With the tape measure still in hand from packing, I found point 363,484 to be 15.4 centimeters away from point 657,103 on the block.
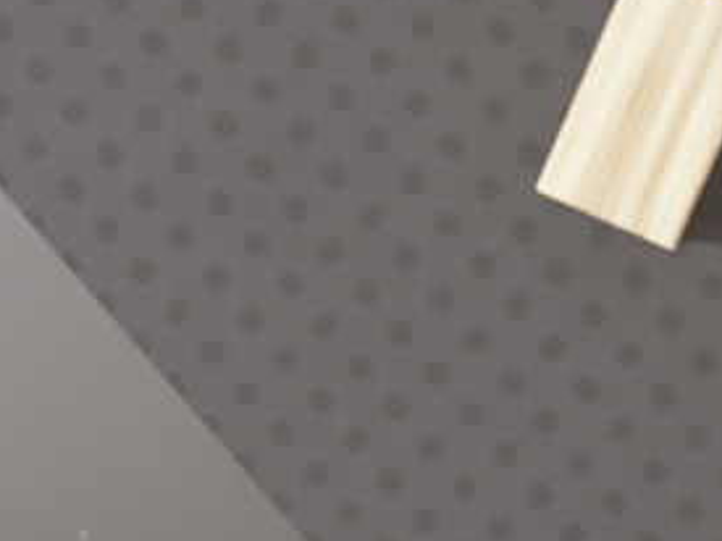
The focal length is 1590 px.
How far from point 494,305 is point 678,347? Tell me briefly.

5.8 centimeters

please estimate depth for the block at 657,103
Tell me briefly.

It's 44.5 centimeters away.

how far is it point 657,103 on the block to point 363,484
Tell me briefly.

Using the given value, 15.4 centimeters.

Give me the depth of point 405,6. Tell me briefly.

48.4 centimeters from the camera.

